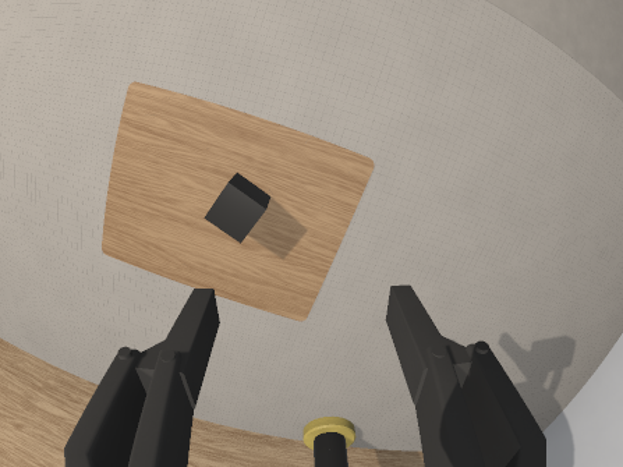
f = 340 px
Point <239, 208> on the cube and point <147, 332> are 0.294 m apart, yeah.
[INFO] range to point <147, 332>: 0.491 m
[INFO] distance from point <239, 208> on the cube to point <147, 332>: 0.294 m
